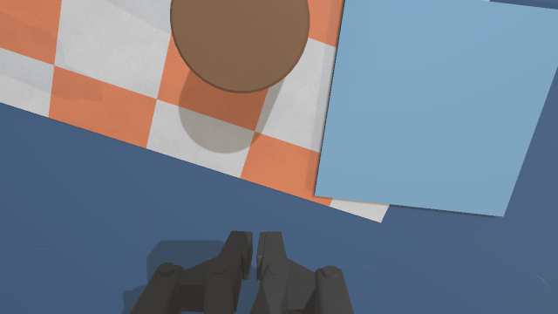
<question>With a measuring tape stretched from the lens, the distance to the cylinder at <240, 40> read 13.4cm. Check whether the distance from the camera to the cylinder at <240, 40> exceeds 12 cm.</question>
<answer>Yes.</answer>
